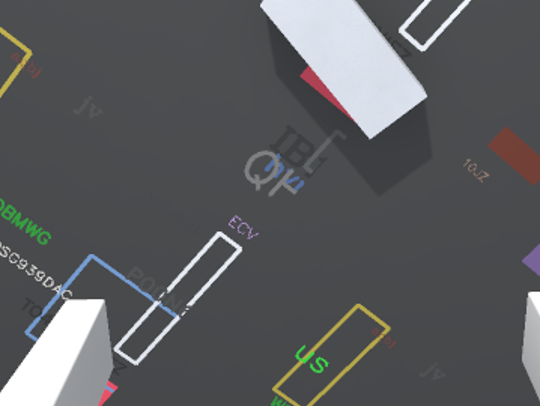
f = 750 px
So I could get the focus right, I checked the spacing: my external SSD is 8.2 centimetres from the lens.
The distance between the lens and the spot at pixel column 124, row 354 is 46.5 centimetres.
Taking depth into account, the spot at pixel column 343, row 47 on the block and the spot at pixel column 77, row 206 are 17.7 centimetres apart.
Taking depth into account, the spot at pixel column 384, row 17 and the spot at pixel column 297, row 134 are 7.8 centimetres apart.
